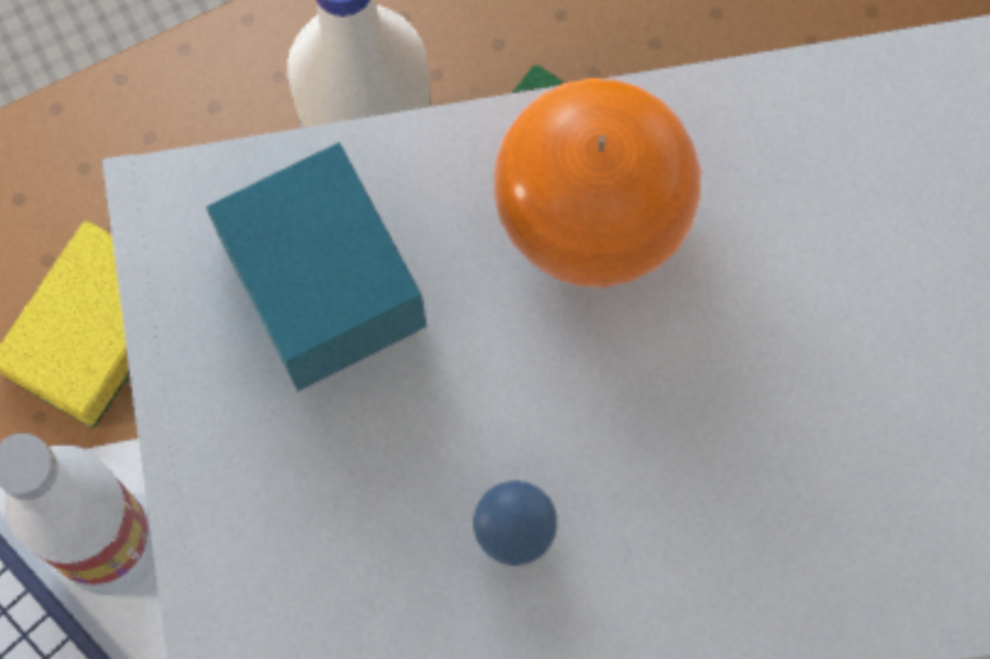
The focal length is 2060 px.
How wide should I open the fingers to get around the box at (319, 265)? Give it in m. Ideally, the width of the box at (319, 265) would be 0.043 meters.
0.055 meters
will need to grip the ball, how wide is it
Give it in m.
0.03 meters
